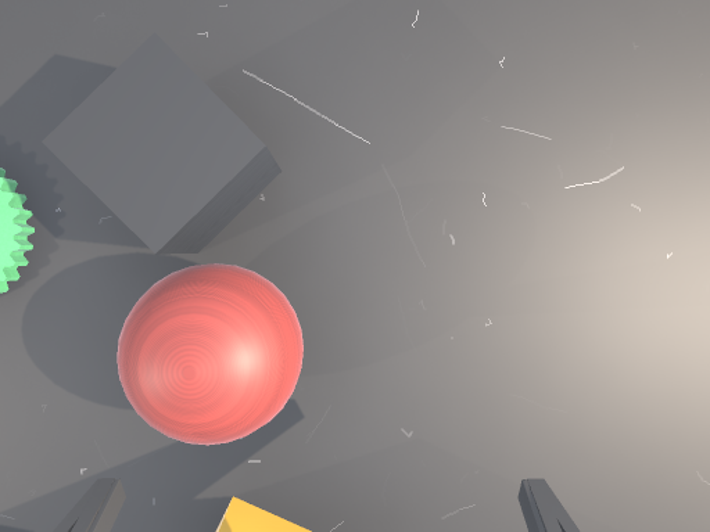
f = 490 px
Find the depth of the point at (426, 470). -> The camera depth at the point at (426, 470) is 19.1 cm.
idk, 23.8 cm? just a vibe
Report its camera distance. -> Along the camera's viewing axis, the point at (426, 470) is 19.1 cm out.
